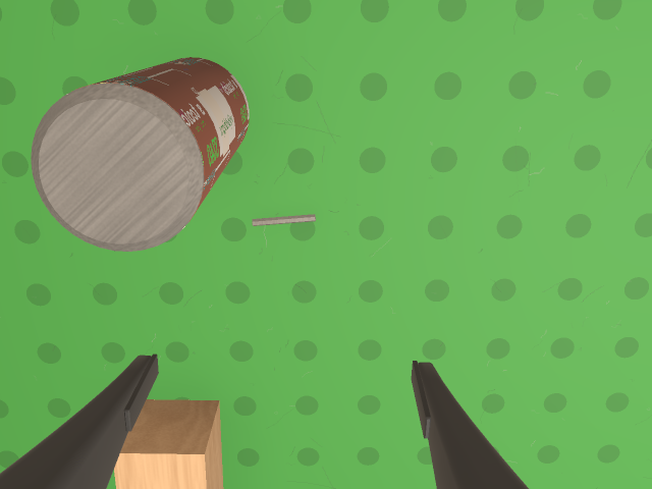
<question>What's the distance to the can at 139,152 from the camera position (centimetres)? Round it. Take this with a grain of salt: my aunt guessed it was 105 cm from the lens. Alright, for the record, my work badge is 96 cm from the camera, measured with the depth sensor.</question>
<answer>19 cm.</answer>
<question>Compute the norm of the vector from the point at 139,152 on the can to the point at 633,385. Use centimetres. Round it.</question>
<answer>32 cm.</answer>
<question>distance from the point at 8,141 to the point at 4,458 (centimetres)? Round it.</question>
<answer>20 cm.</answer>
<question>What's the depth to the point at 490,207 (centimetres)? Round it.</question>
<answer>33 cm.</answer>
